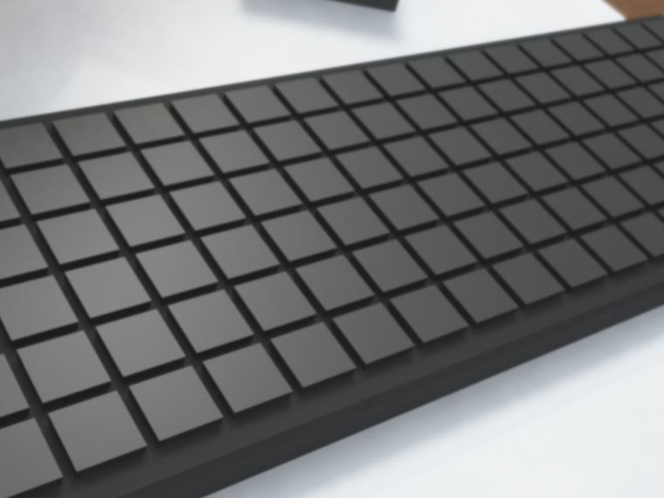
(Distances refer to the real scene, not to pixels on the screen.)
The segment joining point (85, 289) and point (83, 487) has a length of 2.1 inches.
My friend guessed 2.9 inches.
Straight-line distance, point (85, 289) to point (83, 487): 2.1 inches.
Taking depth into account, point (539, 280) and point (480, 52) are 4.8 inches apart.
